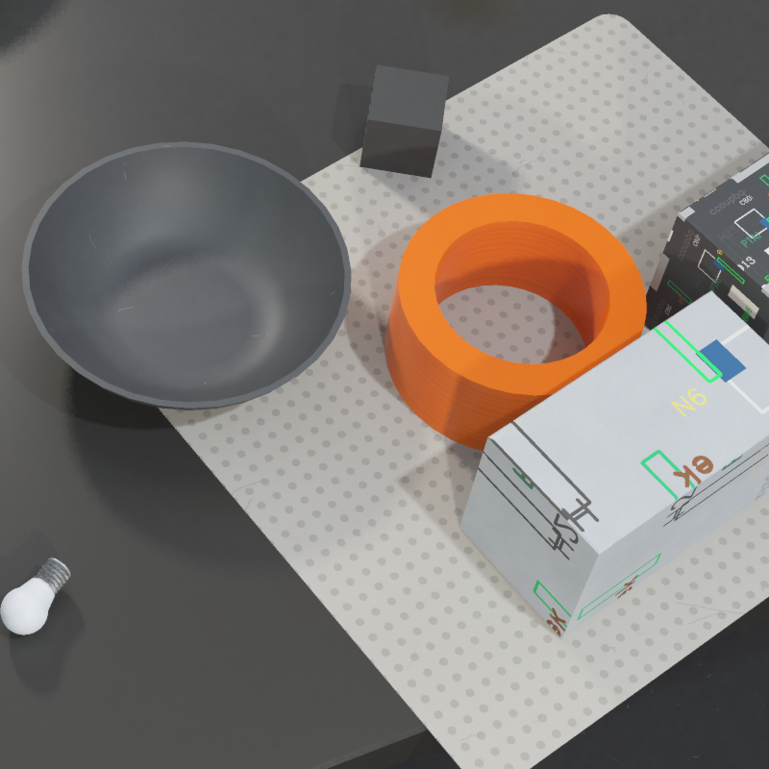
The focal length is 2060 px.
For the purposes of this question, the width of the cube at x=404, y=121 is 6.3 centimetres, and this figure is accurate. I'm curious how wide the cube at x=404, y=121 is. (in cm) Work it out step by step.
Actual size = 6.3 cm (your figure)
There's nothing to calculate: the width is 6.3 cm.
